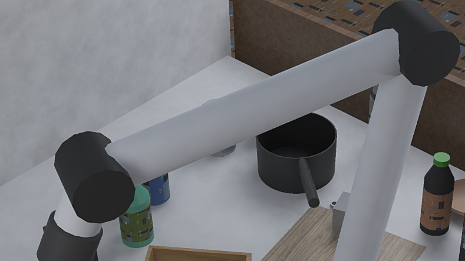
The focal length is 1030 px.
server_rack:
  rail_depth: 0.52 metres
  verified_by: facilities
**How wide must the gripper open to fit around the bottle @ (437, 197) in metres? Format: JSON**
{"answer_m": 0.06}

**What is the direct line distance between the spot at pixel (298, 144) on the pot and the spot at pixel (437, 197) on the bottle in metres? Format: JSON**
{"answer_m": 0.4}

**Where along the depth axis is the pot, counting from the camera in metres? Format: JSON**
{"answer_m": 2.28}

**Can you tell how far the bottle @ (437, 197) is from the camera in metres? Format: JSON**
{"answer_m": 1.97}

